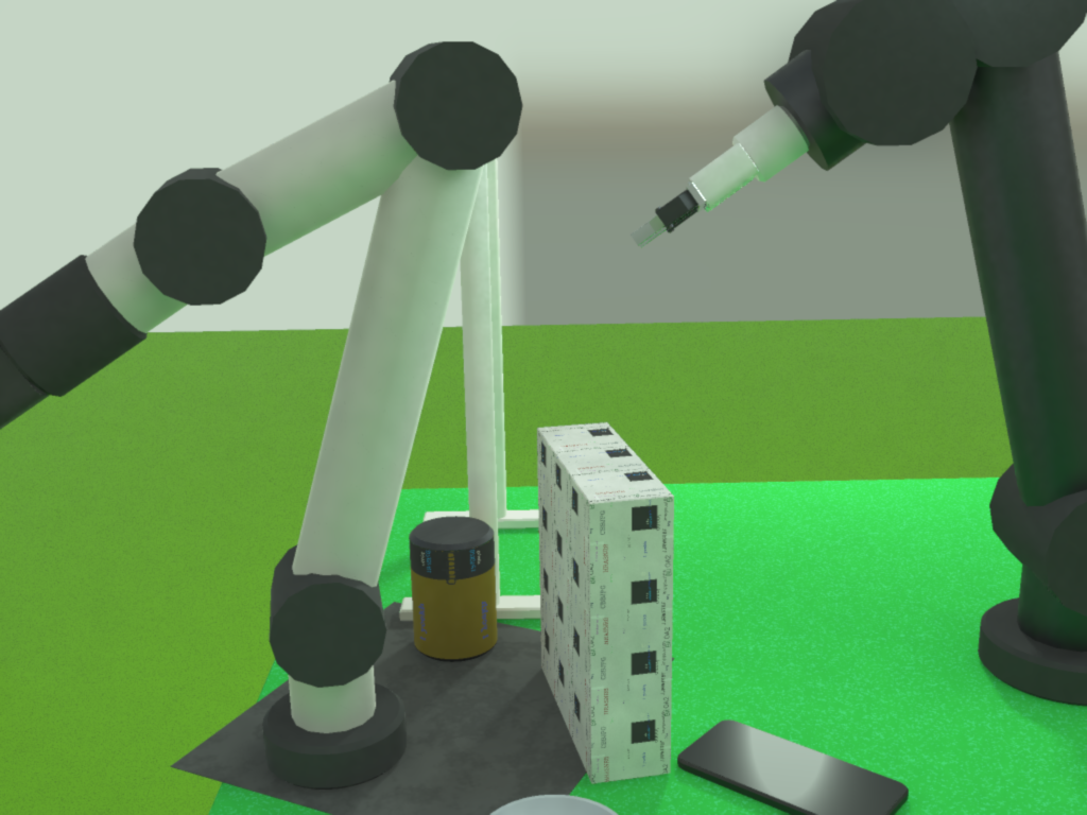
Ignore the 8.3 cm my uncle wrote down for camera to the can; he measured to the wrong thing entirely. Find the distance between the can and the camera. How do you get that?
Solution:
Real size ≈ 12.6 cm
Endpoints: (450, 516), (455, 661)
Apparent size = √((455 − 450)² + (661 − 516)²) = 145 px
Focal length ≈ 1210 px
Depth = focal length × real size ÷ apparent size = 1210 × 12.6 ÷ 145 = 105.1 cm
